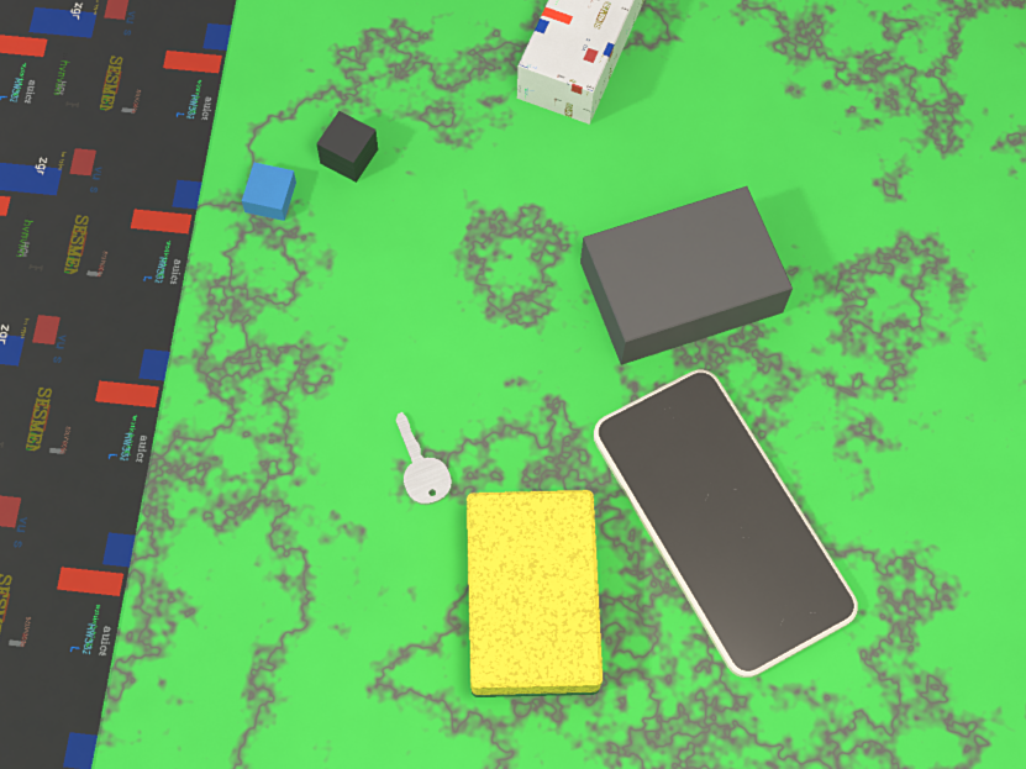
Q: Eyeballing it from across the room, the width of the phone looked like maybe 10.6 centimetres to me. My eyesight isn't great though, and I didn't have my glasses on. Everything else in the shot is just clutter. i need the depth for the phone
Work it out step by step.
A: Real size ≈ 7.5 cm
Edge pixels: (663, 558), (785, 485)
Apparent size = sqrt((785 - 663)^2 + (558 - 485)^2) = 142 px
Focal length ≈ 1770 px
Depth = focal length * real size / apparent size = 1770 * 7.5 / 142 = 93.5 cm
